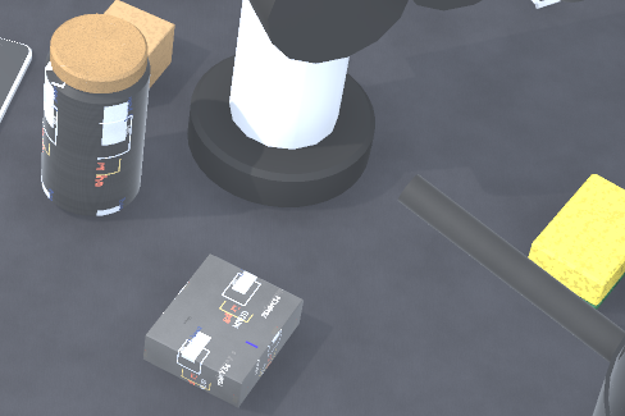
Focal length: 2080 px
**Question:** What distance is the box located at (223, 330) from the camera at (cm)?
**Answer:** 137

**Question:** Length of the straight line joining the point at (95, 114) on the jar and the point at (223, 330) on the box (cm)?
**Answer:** 17

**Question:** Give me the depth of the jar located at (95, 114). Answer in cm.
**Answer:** 138

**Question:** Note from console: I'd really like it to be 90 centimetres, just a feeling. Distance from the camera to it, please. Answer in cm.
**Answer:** 138

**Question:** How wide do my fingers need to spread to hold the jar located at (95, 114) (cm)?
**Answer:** 7

